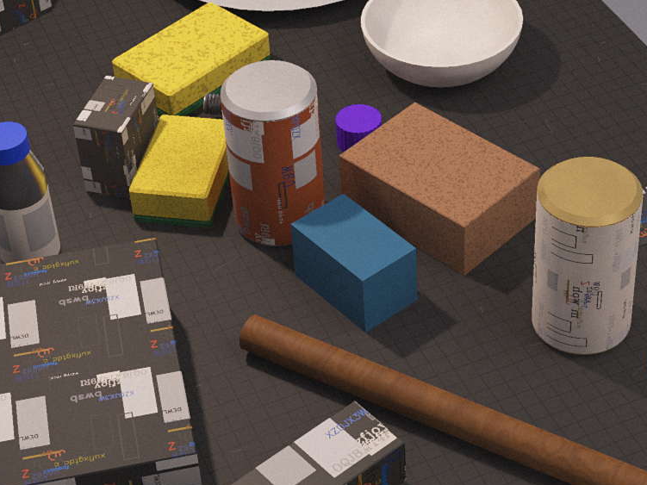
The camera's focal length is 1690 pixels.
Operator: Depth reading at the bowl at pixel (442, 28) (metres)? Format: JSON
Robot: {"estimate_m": 1.382}
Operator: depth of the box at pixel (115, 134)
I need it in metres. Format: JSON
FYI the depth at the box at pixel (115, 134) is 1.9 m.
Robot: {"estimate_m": 1.9}
